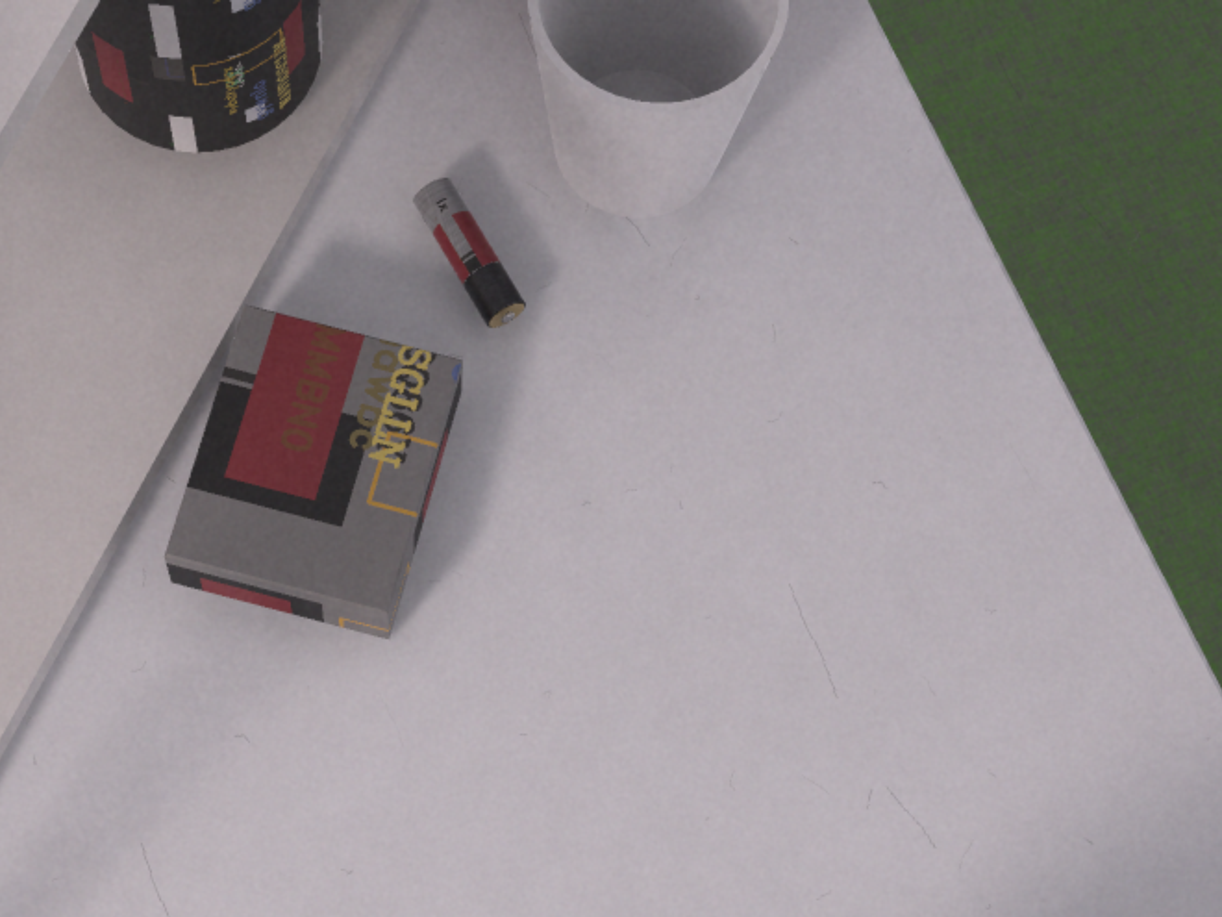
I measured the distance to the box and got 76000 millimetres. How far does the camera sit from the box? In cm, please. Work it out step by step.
76000 millimetres can't be right, so I'll go by the picture.
Actual size ≈ 7.2 cm
Opposite edges: (202, 438), (426, 503)
Size in pixels = √((426 − 202)² + (503 − 438)²) = 233 px
Focal length ≈ 2970 px
Distance from the camera = focal length × actual size / size in pixels = 2970 × 7.2 / 233 = 91.8 cm
